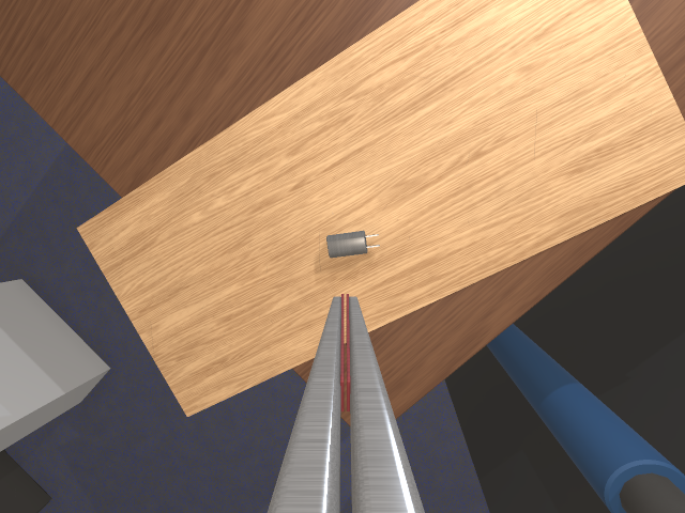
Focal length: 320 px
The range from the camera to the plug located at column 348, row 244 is 37.5 centimetres.
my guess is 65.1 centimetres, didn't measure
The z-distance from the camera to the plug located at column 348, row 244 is 37.5 centimetres.
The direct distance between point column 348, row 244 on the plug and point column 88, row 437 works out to 174.6 centimetres.
